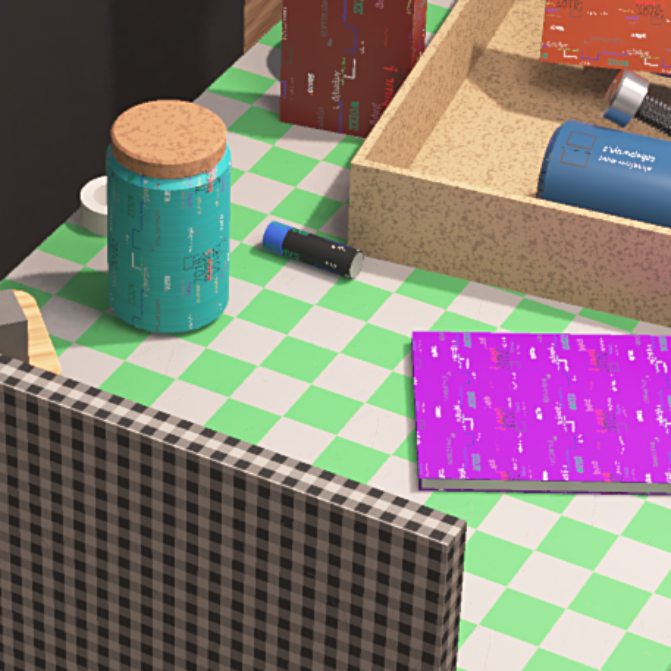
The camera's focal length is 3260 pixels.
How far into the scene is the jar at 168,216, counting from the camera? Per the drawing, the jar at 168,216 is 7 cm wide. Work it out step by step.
Real size = 7.0 cm (your figure)
Edges: (107, 217), (229, 217)
Size in pixels = 229 - 107 = 122 px
Distance = focal length * real size / size in pixels = 3260 * 7.0 / 122 = 187.0 cm
